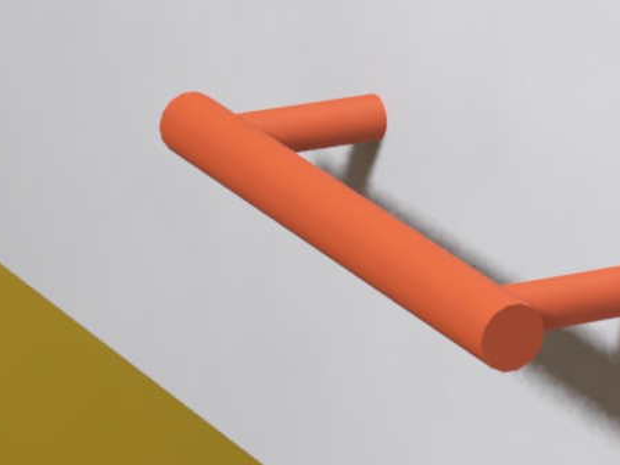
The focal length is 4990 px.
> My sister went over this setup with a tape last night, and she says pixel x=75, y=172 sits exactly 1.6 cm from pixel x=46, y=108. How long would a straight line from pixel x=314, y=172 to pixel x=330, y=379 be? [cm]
Straight line: 8.2 cm.
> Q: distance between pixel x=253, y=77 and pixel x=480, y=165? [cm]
It comes to 8.2 cm.
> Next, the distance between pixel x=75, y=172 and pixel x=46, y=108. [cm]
From what you told me, 1.6 cm.
